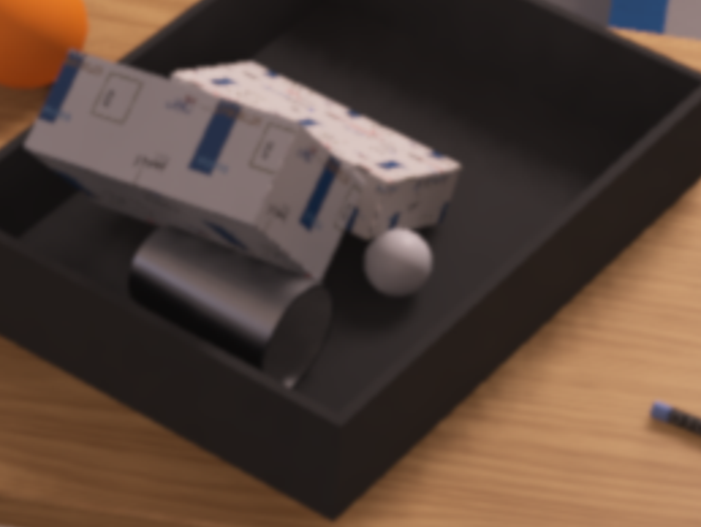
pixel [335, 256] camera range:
6.8 feet.
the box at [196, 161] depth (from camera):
6.2 feet.
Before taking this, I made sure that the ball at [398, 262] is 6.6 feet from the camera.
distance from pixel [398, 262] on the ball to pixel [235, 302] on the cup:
0.4 feet.
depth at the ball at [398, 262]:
6.6 feet.
